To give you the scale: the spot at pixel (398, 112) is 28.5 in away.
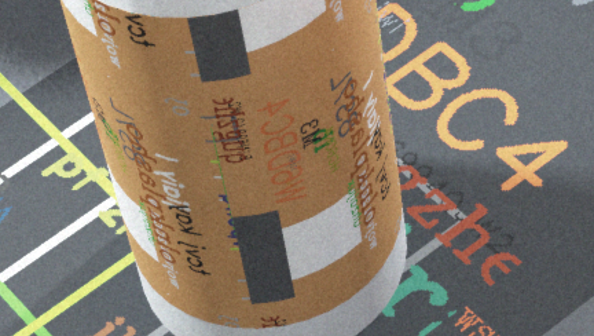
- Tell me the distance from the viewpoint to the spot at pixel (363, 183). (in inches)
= 24.8
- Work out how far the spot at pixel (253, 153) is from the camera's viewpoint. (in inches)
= 23.4
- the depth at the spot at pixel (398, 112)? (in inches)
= 28.5
